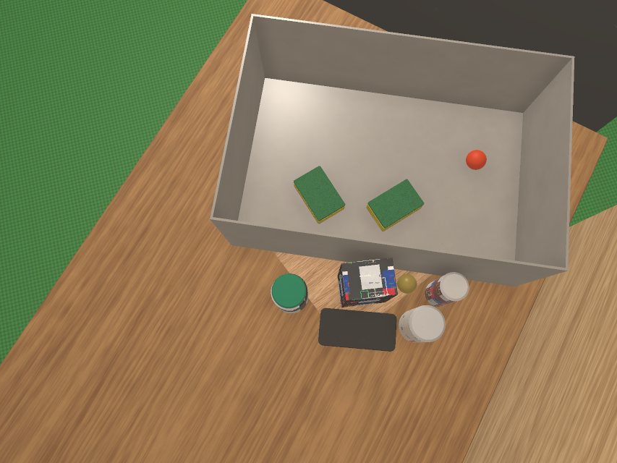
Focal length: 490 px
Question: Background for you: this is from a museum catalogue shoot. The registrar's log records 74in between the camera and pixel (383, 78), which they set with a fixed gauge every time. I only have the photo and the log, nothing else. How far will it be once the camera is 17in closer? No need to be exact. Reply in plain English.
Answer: That comes to 57in.

